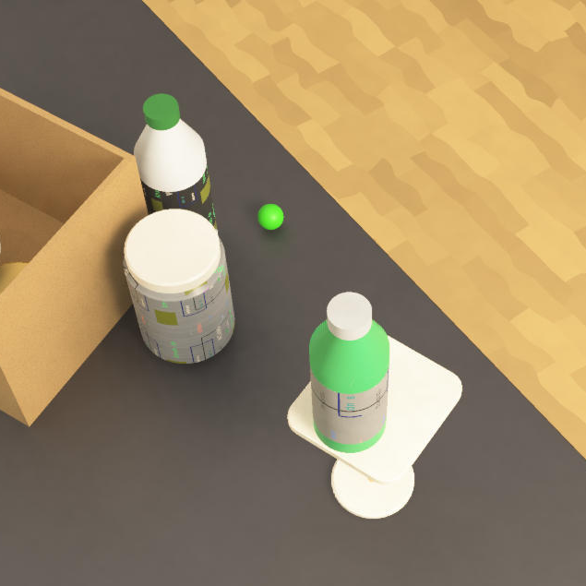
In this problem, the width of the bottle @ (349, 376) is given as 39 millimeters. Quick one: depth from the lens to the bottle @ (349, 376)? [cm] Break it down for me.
Actual span ≈ 3.9 cm (given)
Edge pixels: (310, 372), (388, 372)
Span in pixels = 388 − 310 = 78 px
Focal length ≈ 1260 px
Depth = focal length × actual span / span in pixels = 1260 × 3.9 / 78 = 63.0 cm
